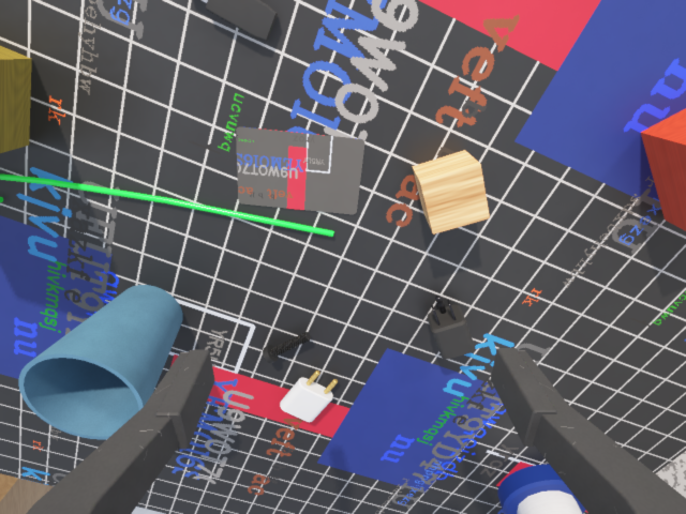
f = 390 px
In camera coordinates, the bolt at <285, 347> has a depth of 32.9 cm.
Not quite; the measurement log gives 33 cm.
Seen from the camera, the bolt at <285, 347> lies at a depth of 33 cm.
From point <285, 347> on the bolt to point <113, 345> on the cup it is 13.1 cm.
